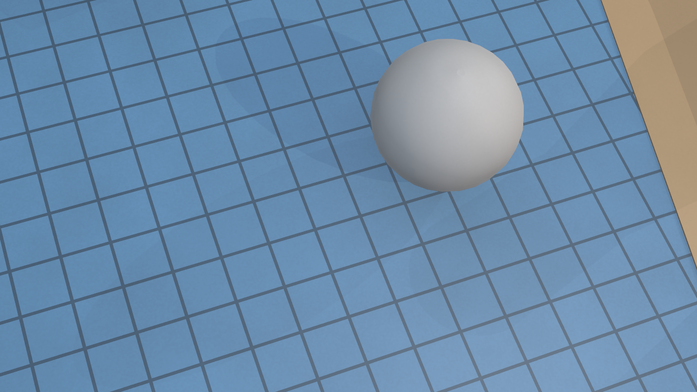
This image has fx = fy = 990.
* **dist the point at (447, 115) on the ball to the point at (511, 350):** 7 centimeters
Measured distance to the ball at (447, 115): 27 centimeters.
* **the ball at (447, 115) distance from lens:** 27 centimeters
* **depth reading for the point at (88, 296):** 28 centimeters
